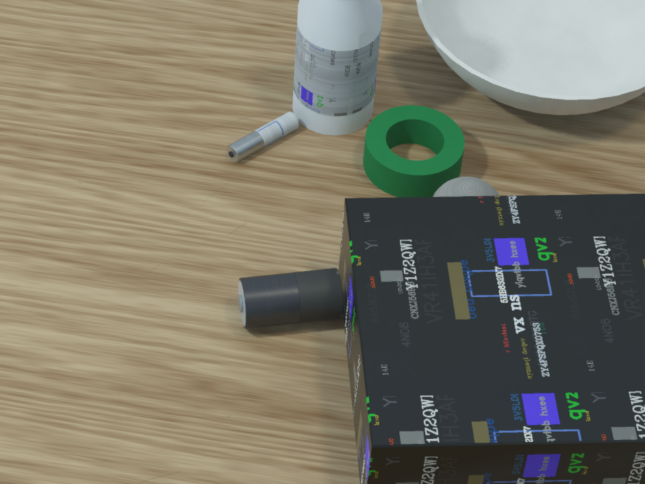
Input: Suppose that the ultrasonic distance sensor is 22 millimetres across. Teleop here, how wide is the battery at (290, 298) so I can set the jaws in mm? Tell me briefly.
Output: 25 millimetres
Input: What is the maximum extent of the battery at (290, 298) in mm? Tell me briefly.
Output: around 52 millimetres
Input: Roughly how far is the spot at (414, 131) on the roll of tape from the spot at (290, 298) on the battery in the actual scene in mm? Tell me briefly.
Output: About 152 millimetres.
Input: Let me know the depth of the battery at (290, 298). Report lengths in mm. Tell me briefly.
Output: Somewhere near 927 millimetres.
